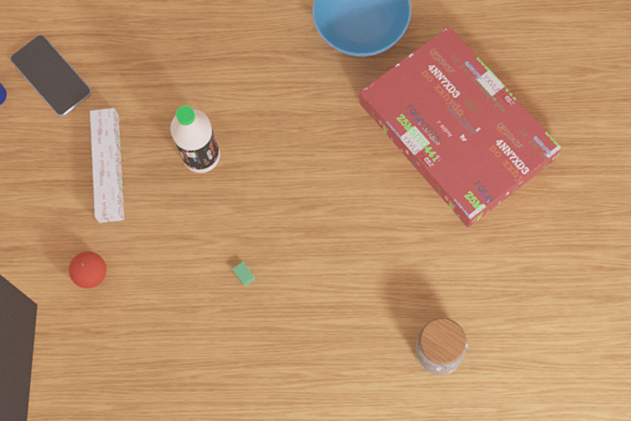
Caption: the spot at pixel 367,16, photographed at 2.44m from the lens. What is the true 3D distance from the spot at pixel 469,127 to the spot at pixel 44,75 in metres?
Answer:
I get 0.92m.
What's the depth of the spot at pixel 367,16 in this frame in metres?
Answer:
You said it's 2.44m.
